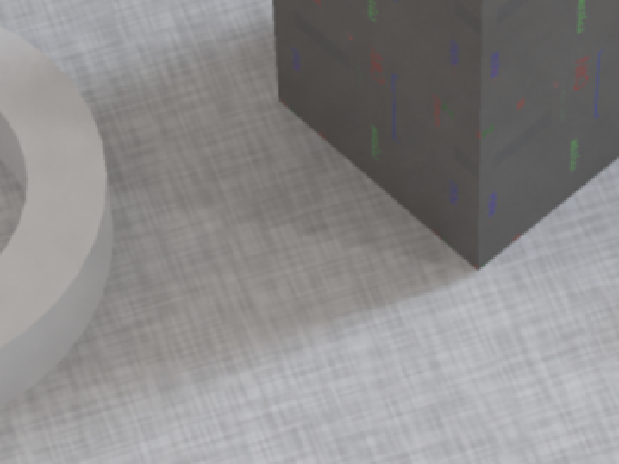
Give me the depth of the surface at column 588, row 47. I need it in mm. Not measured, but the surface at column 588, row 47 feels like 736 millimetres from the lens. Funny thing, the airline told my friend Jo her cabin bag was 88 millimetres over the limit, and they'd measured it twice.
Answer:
915 millimetres
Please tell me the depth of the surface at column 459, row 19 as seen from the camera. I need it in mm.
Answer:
875 millimetres
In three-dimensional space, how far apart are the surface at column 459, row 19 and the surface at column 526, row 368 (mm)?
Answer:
102 millimetres
